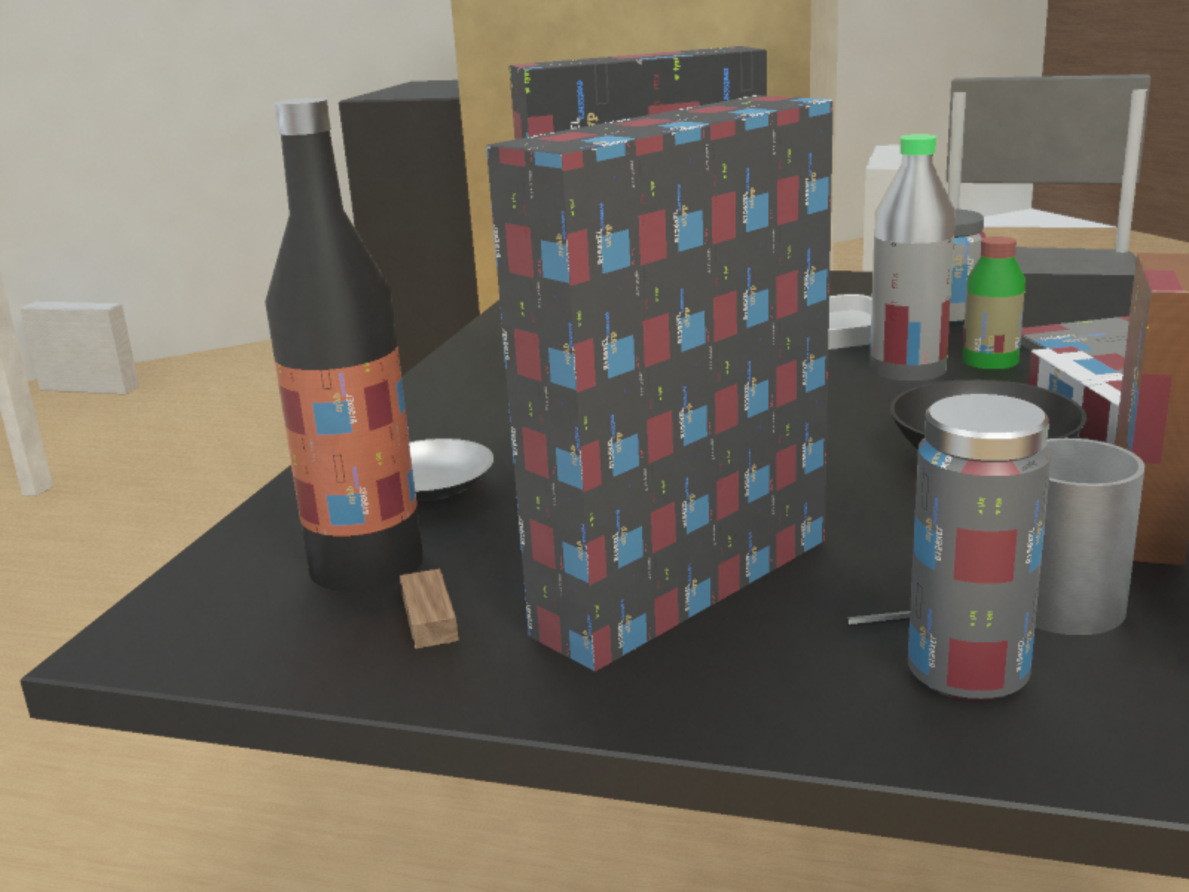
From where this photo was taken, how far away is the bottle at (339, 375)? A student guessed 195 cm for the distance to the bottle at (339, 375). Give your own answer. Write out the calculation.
True size ~ 7.4 cm
Edges: (273, 352), (395, 335)
Apparent size = sqrt((395 - 273)**2 + (352 - 335)**2) = 123 px
Focal length ~ 1210 px
Depth = focal length * true size / apparent size = 1210 * 7.4 / 123 = 72.8 cm
